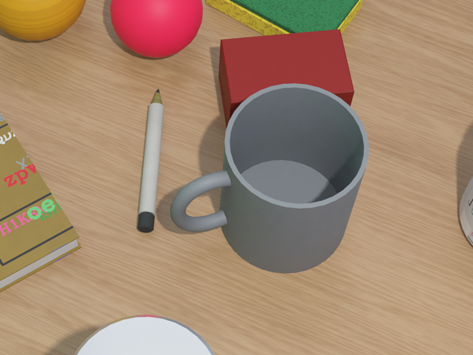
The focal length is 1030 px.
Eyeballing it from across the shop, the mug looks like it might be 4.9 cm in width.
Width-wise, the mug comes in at 8.9 cm.
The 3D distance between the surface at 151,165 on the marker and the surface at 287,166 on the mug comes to 9.4 cm.
